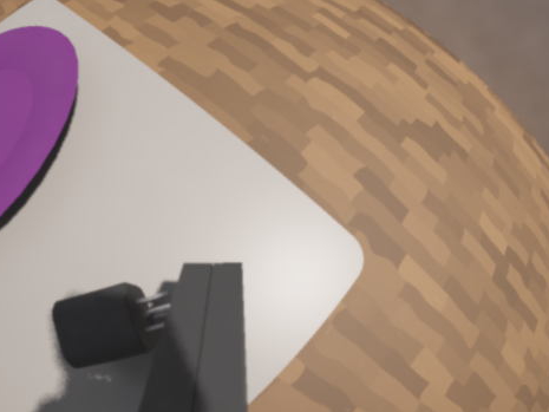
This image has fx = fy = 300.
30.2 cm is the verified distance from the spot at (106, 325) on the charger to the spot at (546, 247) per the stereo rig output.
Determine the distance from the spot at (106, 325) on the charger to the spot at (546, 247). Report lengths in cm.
30.2
